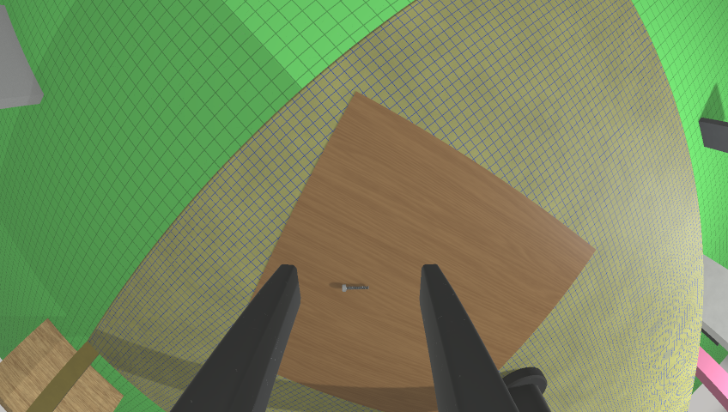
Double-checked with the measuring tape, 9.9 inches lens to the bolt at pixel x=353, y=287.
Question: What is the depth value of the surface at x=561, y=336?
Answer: Approximately 11.1 inches.

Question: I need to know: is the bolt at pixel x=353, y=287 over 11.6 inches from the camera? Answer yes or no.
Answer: No.

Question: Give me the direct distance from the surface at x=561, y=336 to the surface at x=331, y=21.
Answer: Approximately 30.9 inches.

